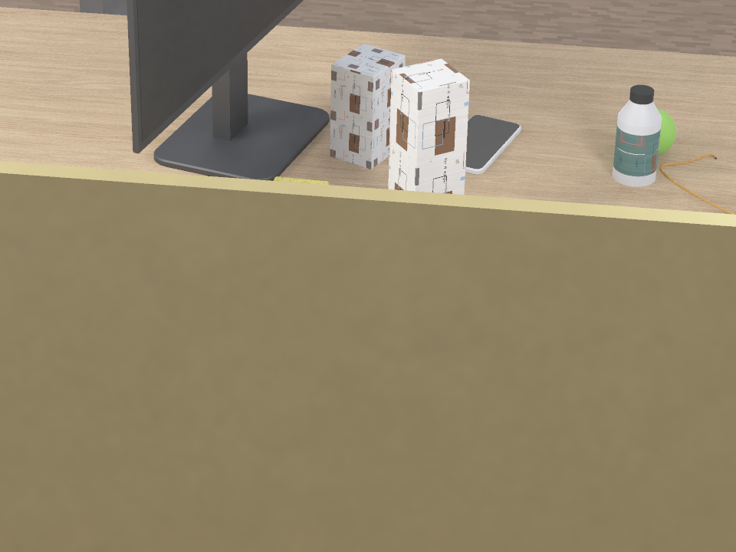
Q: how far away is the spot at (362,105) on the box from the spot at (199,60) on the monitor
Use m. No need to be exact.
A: ~0.2 metres
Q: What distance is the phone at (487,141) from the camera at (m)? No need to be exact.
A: ~2.8 metres
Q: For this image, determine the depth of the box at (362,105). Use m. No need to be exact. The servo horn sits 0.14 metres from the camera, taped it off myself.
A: ~2.7 metres
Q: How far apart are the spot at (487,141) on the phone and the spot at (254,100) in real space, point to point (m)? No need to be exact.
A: ~0.3 metres
